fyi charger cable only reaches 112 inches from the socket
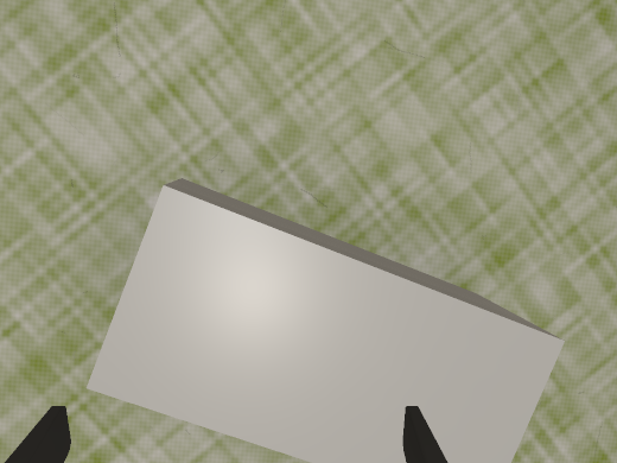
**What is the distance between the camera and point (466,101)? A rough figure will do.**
About 7 inches from the camera.

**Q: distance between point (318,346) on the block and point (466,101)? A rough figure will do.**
Approximately 4 inches.

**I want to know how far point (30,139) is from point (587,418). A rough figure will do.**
The distance is about 7 inches.

